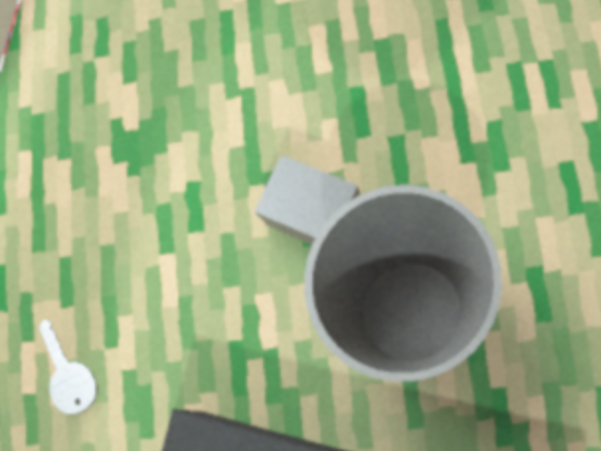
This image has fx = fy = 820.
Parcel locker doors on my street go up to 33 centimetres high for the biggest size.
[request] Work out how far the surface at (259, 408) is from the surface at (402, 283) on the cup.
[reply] 9.2 centimetres.
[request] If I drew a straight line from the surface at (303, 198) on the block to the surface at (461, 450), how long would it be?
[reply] 14 centimetres.
